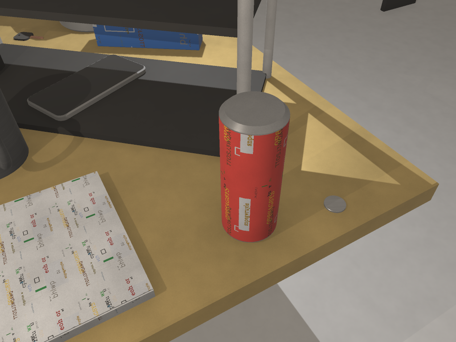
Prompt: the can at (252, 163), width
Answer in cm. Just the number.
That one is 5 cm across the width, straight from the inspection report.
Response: 5

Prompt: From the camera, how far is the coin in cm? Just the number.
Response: 39.1

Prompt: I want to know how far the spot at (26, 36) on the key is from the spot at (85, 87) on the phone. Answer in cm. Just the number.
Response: 24.4

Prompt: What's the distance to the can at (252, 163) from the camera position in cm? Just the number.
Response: 28.8

